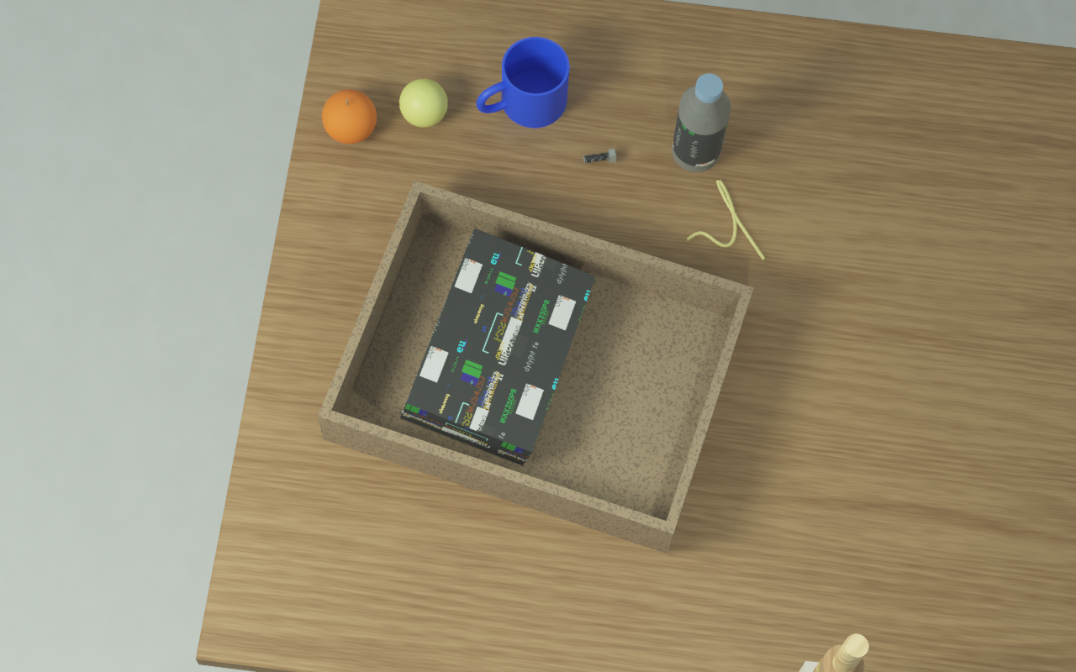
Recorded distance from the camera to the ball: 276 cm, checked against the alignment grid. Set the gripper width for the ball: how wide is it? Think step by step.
Distance from the camera ≈ 276.0 cm (your figure)
Endpoints: (406, 86), (440, 119)
Span in the image = sqrt((440 - 406)^2 + (119 - 86)^2) = 47 px
Focal length ≈ 1990 px
True span = distance from the camera * span in the image / focal length = 276.0 * 47 / 1990 = 6.5 cm
